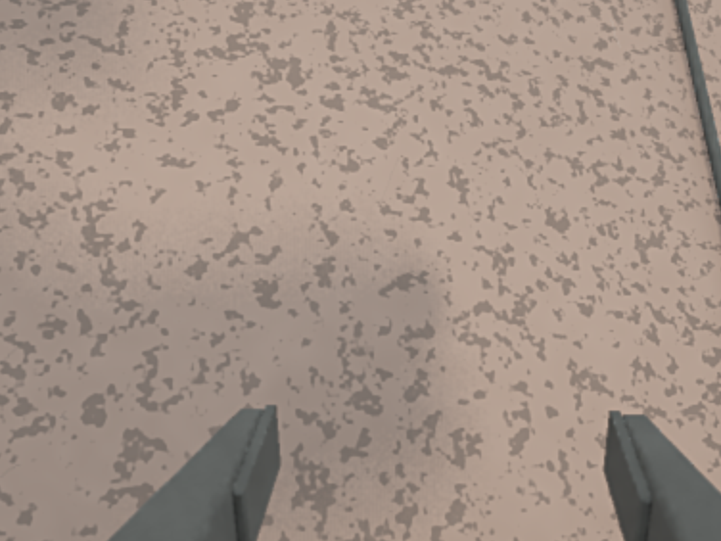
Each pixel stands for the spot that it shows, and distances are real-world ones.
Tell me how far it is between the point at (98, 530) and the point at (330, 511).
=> The distance is about 1.6 inches.
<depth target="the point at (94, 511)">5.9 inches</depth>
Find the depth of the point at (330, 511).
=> It's 6.1 inches away.
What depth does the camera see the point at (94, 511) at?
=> You said it's 5.9 inches.
